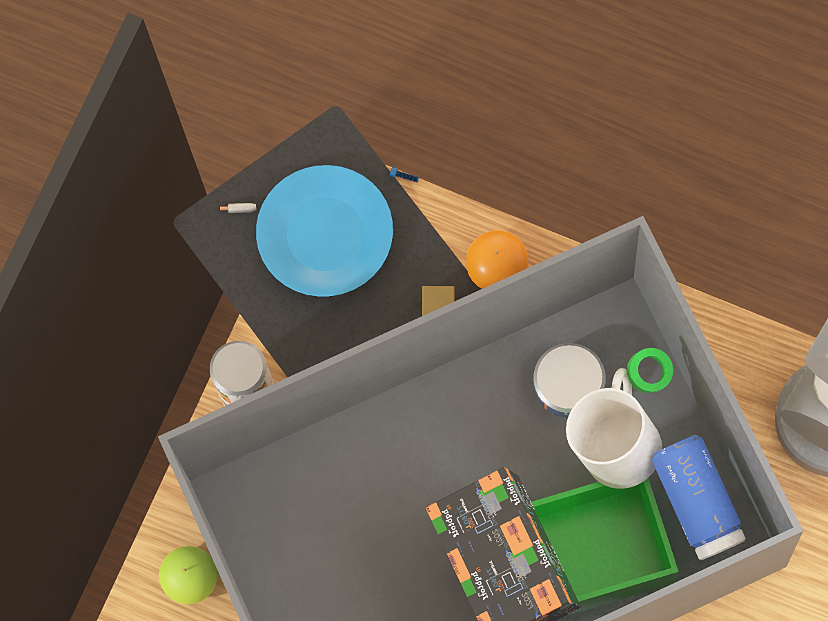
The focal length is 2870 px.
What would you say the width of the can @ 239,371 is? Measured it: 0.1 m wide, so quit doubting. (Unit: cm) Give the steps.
Actual span = 10.0 cm (given)
No estimate is needed, so the answer is 10.0 cm.
